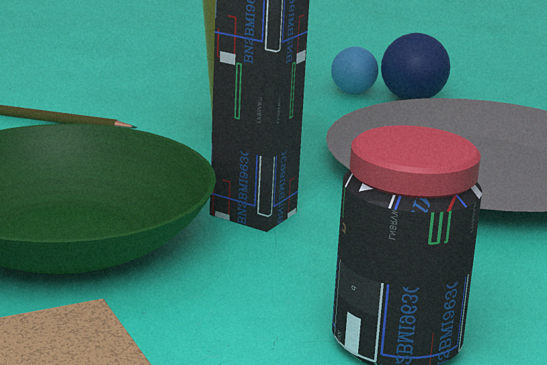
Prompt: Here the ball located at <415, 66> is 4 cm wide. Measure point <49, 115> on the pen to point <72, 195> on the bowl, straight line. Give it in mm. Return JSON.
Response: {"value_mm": 115}

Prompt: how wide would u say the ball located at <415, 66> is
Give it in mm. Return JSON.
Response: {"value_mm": 40}

